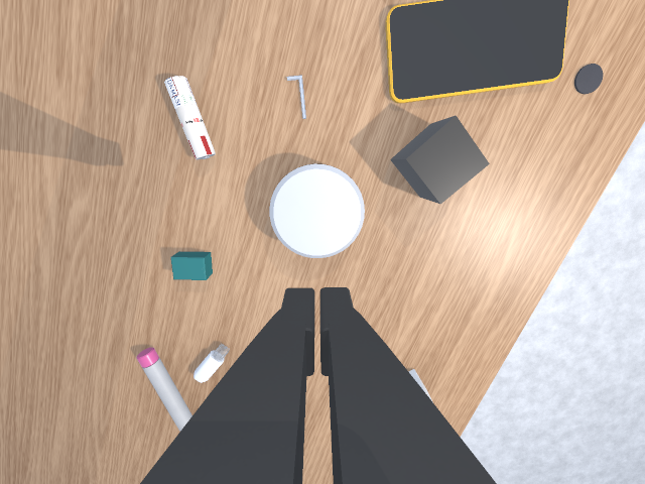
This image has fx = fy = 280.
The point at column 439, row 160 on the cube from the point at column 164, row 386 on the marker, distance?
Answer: around 36.6 centimeters
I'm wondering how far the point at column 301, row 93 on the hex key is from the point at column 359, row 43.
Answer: around 6.4 centimeters
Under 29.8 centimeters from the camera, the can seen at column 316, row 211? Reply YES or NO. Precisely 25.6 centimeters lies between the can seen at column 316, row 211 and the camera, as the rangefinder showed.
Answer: YES
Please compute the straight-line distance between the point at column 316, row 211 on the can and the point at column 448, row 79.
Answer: around 17 centimeters
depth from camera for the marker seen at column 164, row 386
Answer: around 32.9 centimeters
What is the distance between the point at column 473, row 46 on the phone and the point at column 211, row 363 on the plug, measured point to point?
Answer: around 41.9 centimeters
